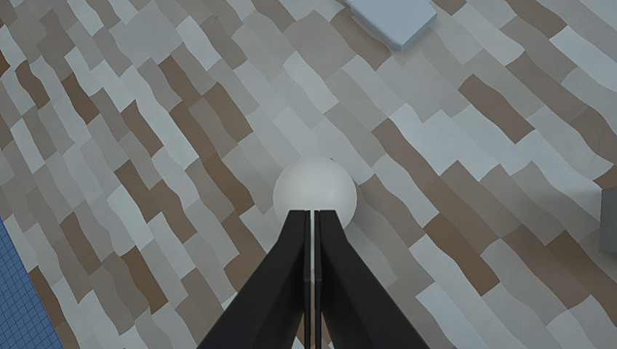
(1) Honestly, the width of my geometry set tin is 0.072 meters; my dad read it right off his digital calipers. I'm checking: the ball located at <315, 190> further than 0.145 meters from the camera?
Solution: yes
